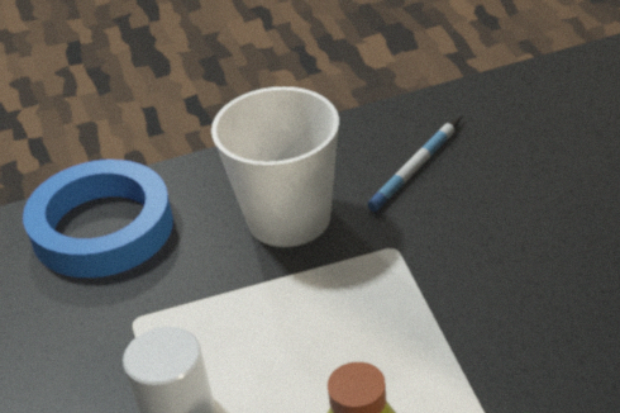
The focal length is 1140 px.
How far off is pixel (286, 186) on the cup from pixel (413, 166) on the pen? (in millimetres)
Roughly 138 millimetres in a straight line.

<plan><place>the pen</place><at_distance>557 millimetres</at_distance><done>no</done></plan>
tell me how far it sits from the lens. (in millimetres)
It's 907 millimetres away.

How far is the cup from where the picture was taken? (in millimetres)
It's roughly 806 millimetres from the lens.

